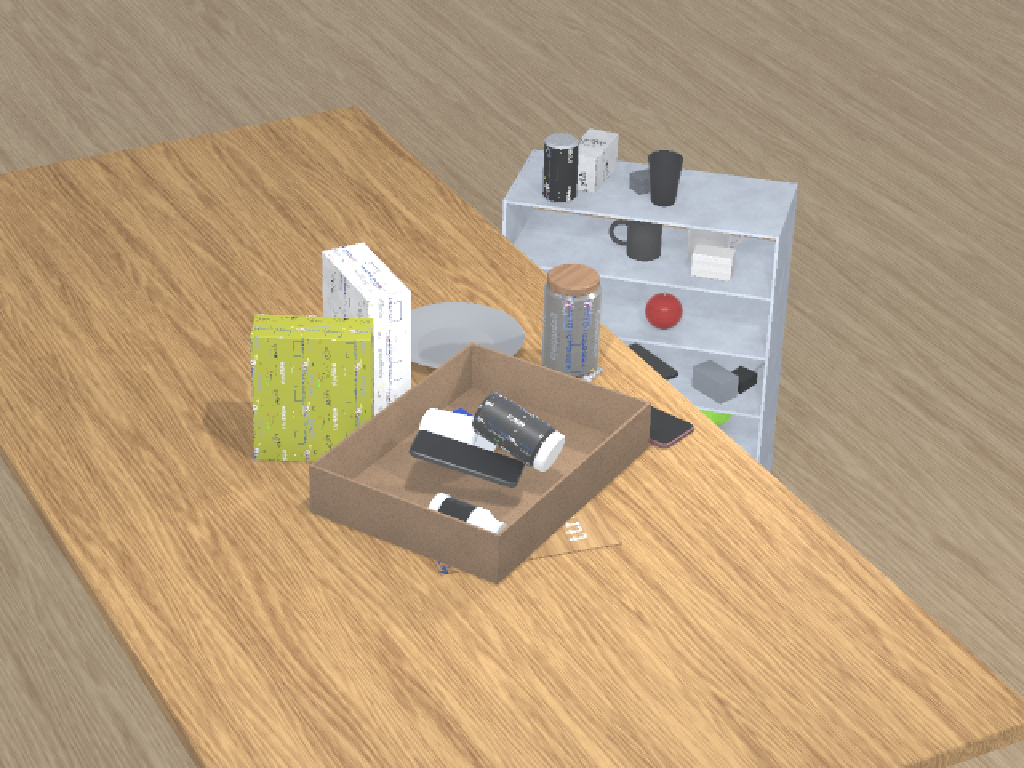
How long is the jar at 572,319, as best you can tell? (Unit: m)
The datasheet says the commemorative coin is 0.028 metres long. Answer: 0.16 metres
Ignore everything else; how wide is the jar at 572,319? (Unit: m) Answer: 0.08 metres
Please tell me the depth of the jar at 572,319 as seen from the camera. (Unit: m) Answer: 3.49 metres
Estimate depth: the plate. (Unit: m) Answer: 3.65 metres
